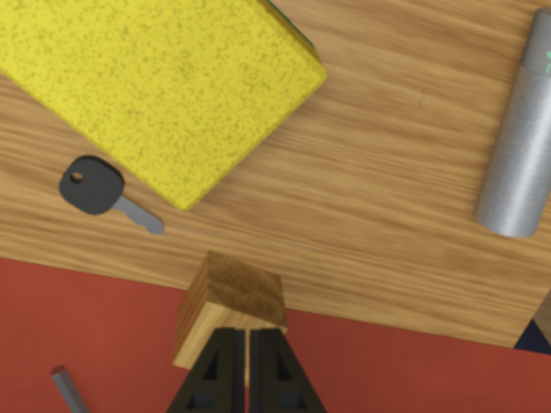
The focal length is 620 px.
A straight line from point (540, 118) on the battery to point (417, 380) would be 12.8 centimeters long.
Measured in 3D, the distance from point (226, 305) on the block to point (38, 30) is 9.9 centimeters.
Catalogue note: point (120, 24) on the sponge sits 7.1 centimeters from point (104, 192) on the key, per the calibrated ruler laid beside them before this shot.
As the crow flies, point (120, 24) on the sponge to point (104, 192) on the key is 7.1 centimeters.
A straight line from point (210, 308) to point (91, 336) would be 6.9 centimeters long.
